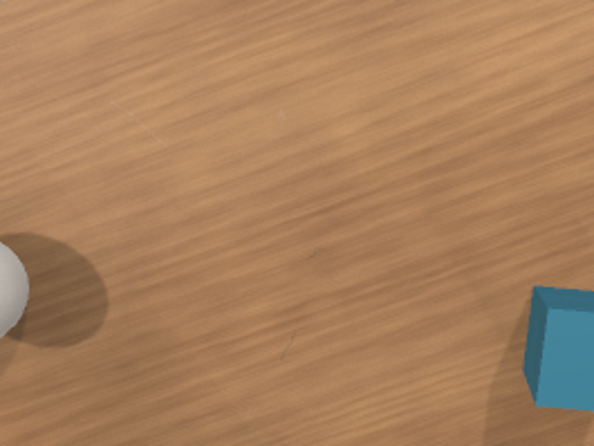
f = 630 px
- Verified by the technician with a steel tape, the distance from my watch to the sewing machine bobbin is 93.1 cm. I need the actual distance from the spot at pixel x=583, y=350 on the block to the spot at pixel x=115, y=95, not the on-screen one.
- 18.9 cm
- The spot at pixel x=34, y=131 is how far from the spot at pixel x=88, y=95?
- 2.4 cm
